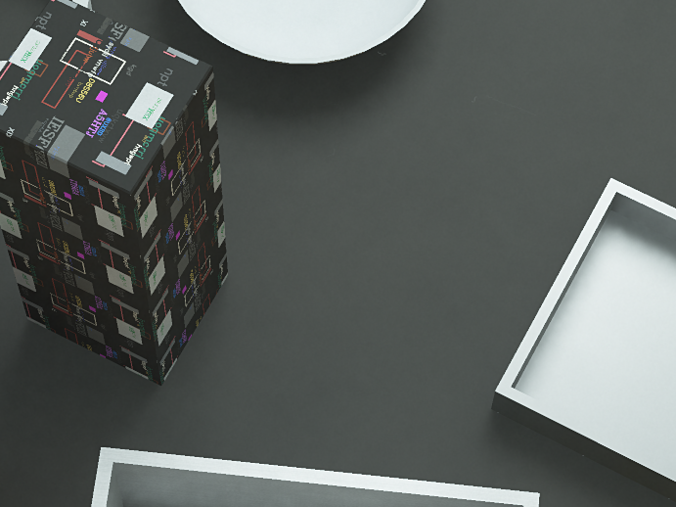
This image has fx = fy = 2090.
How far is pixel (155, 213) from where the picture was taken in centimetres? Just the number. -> 87.3
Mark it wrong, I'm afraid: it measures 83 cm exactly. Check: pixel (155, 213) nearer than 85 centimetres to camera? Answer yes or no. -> Yes
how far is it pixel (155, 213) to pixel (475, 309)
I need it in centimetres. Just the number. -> 21.1
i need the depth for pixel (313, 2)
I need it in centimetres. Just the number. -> 105.1
